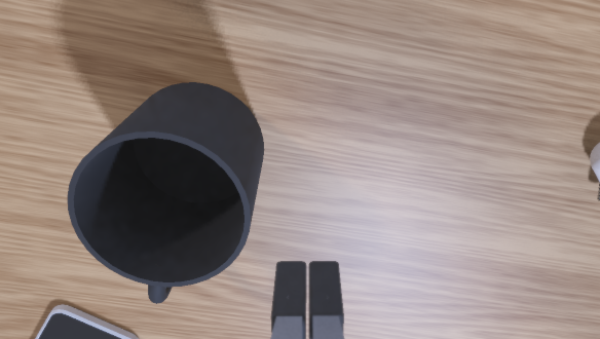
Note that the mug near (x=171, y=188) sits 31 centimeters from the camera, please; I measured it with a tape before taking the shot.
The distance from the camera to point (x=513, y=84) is 28 centimeters.
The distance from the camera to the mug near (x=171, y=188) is 31 centimeters.
